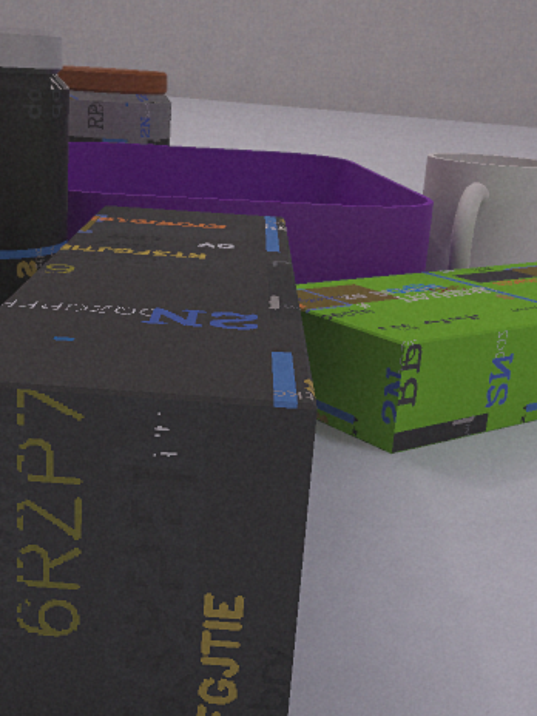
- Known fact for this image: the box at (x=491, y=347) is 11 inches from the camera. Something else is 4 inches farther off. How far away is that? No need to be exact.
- 15 inches.
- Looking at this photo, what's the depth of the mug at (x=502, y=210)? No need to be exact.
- Around 16 inches.
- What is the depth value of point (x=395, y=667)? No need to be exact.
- Around 7 inches.
